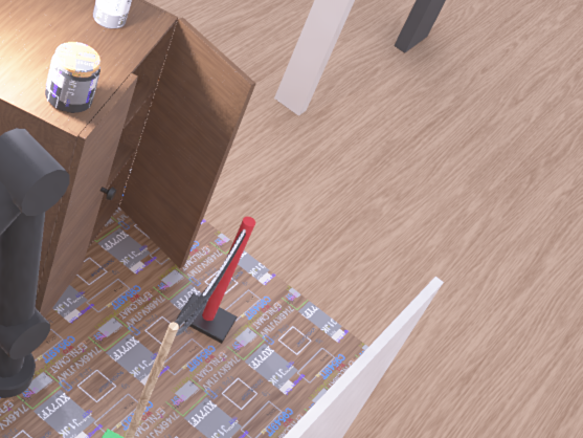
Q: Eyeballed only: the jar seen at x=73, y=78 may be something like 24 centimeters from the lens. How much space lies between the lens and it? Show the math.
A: Real size ≈ 11.7 cm
Edges: (64, 111), (81, 44)
Size in pixels = √((81 - 64)² + (111 - 44)²) = 69 px
Focal length ≈ 1130 px
Depth = focal length · real size / size in pixels = 1130 · 11.7 / 69 = 191.6 cm
